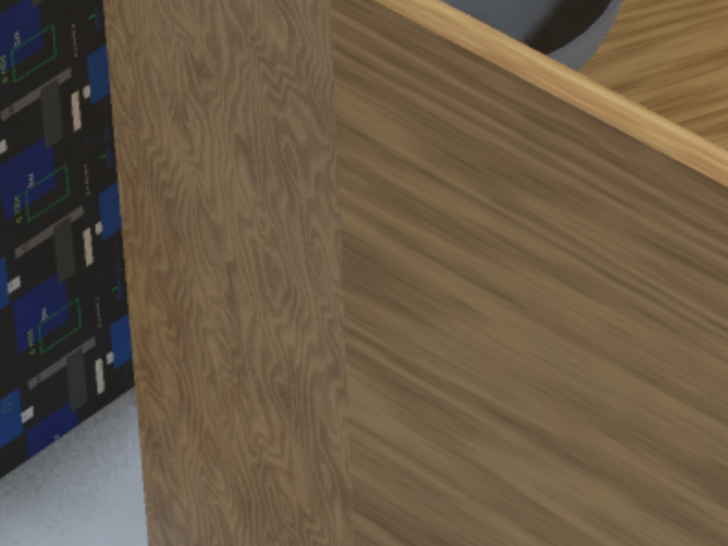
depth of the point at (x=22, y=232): 2.35 m
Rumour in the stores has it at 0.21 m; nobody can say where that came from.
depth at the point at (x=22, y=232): 2.35 m
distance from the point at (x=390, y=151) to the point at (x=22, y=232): 0.56 m
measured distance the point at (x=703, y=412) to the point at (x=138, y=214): 0.45 m
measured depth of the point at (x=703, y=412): 1.77 m
